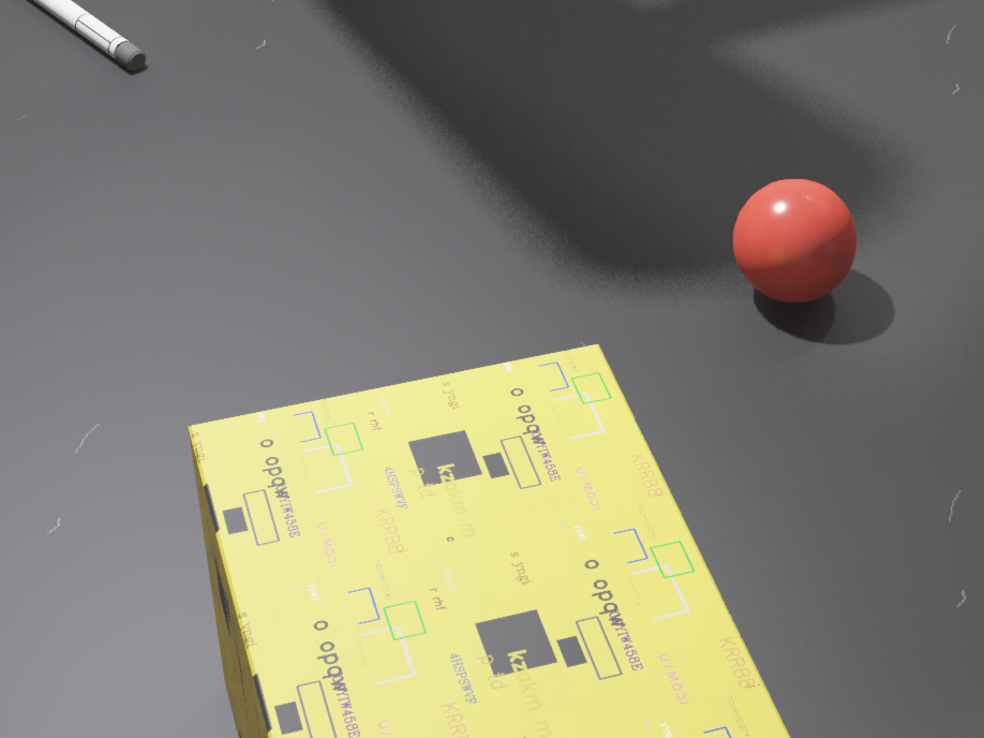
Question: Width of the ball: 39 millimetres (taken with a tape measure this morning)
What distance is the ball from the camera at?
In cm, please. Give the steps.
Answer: Physical size ~ 3.9 cm (as stated)
Opposite edges: (733, 240), (856, 240)
Size in pixels = 856 - 733 = 123 px
Focal length ~ 2330 px
Distance = focal length * physical size / size in pixels = 2330 * 3.9 / 123 = 73.9 cm
